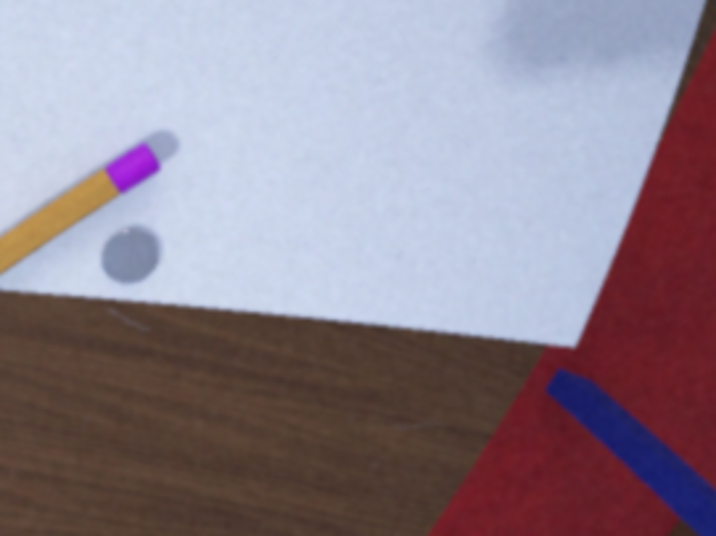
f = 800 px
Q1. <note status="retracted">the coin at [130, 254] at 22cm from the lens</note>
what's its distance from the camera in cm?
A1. Roughly 24.7cm from the viewpoint.

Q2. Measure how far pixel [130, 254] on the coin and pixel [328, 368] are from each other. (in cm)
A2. roughly 9.5cm

